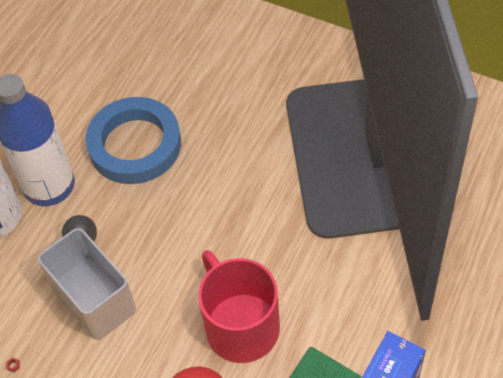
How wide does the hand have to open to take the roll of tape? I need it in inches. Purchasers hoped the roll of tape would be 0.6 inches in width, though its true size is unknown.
4.4

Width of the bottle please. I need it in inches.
2.4

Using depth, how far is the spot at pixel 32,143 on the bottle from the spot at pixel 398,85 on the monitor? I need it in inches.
16.7

